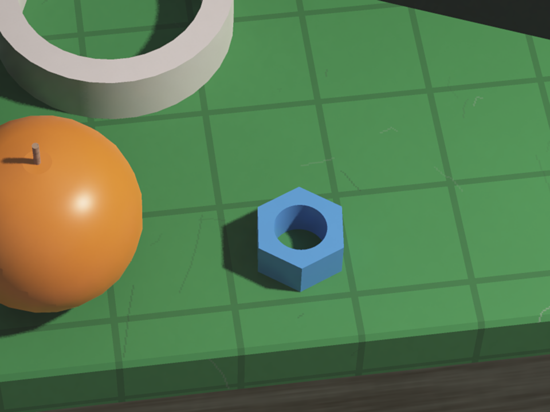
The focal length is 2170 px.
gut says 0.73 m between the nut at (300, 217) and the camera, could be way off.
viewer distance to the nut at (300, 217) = 0.833 m
